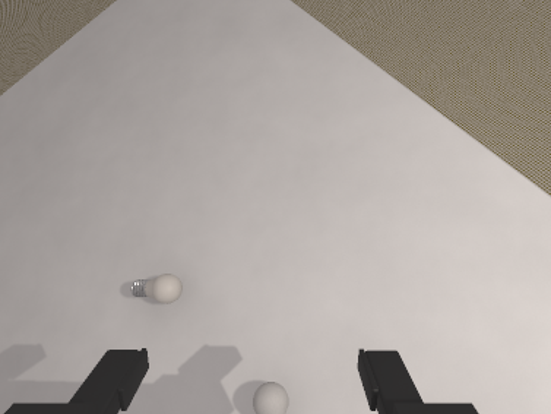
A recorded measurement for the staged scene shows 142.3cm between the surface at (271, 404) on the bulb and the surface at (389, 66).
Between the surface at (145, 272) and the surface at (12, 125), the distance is 29.2cm.
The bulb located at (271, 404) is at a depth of 19.5cm.
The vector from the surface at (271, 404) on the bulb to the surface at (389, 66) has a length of 142.3cm.
